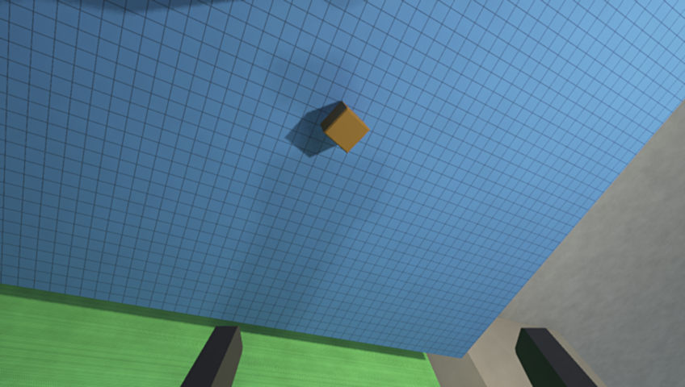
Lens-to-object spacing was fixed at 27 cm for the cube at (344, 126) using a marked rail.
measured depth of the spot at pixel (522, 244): 41.2 cm
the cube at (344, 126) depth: 27 cm
